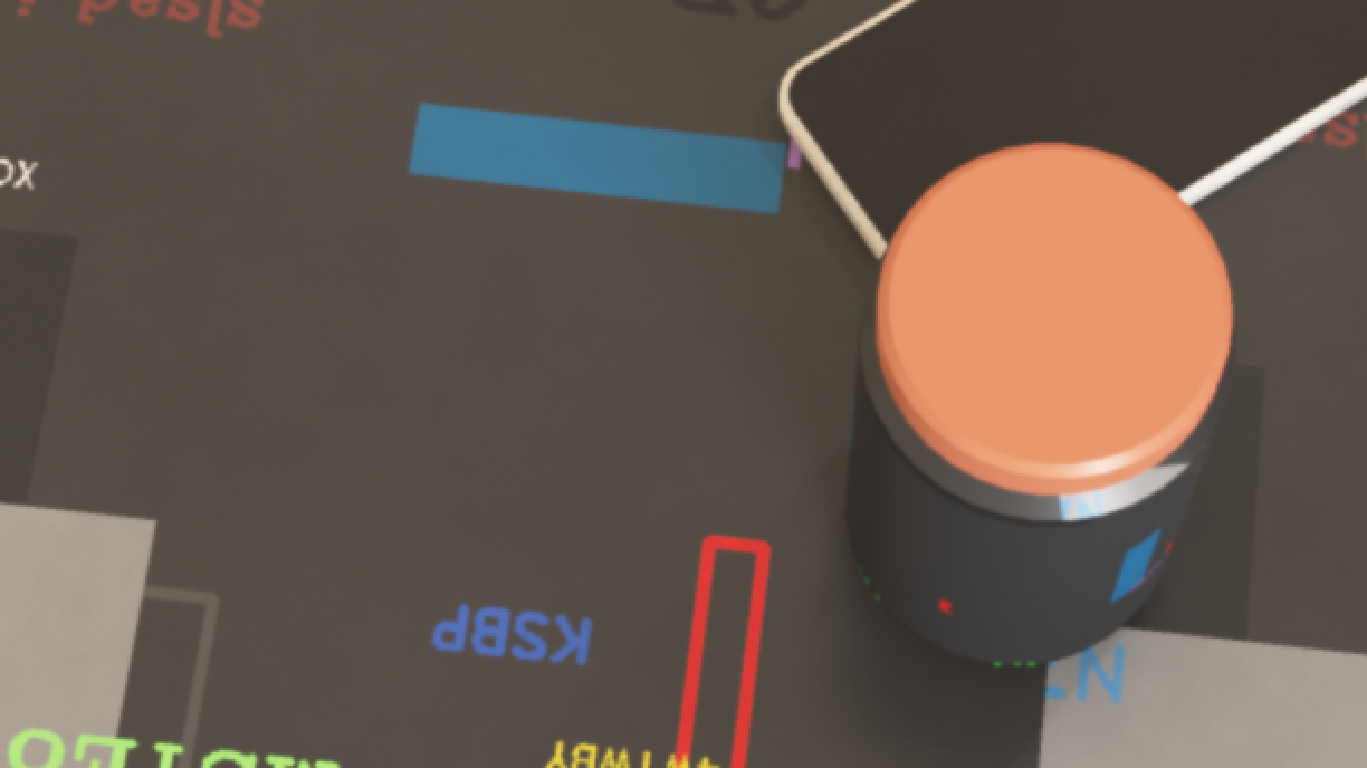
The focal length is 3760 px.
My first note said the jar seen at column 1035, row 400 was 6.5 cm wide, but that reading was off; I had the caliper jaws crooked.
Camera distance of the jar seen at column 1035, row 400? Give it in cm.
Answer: 70.8
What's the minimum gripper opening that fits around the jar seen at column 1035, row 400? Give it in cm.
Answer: 7
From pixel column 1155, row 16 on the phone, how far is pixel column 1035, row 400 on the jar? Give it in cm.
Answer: 19.3
